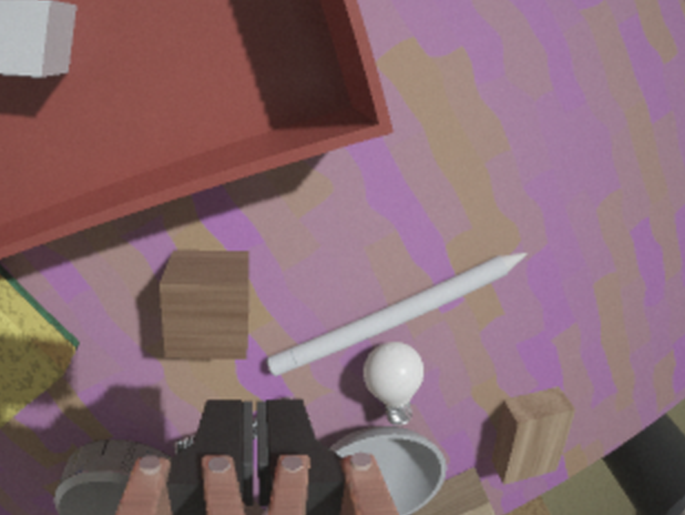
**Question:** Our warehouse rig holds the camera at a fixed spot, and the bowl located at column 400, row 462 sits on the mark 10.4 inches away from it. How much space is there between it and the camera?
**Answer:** 10.4 inches

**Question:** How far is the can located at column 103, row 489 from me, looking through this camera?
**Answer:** 8.3 inches

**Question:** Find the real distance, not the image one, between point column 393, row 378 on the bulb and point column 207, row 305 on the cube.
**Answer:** 3.4 inches

